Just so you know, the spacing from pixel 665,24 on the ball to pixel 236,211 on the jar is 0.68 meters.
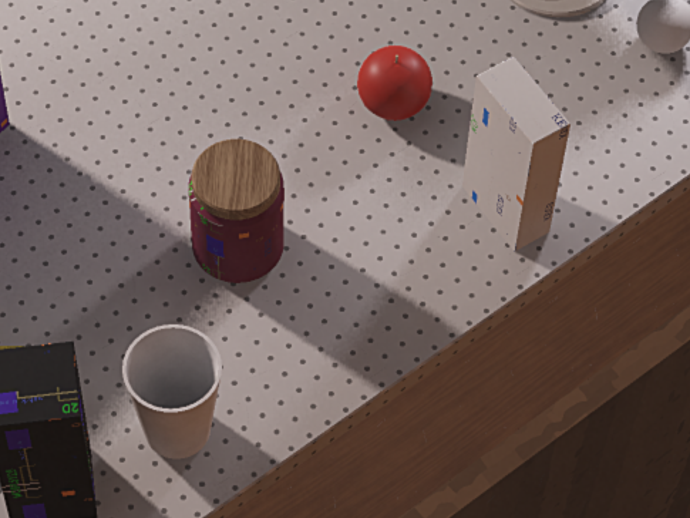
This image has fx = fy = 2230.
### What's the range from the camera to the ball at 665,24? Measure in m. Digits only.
3

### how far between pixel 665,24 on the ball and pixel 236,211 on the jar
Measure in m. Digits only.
0.68

